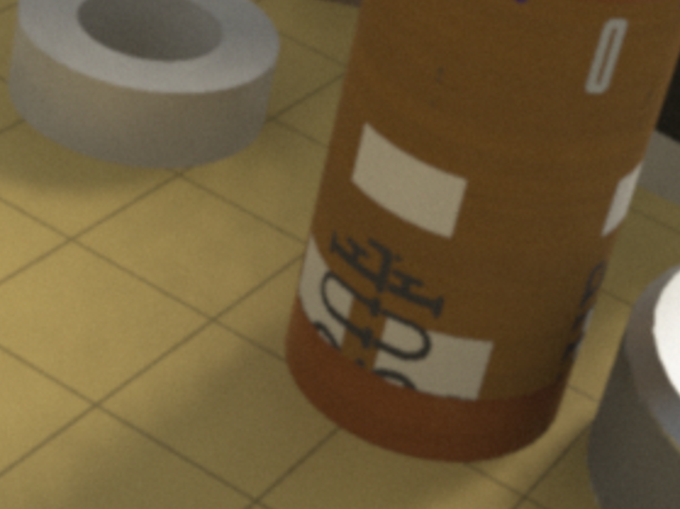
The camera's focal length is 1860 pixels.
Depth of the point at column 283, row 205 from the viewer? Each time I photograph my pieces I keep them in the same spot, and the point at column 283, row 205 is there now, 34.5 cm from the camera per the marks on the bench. It's 34.5 cm.
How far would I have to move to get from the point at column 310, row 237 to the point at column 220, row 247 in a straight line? I get 3.8 cm.
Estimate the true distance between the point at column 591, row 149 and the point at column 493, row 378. It comes to 4.2 cm.
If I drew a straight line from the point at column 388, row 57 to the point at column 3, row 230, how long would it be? Straight line: 8.9 cm.
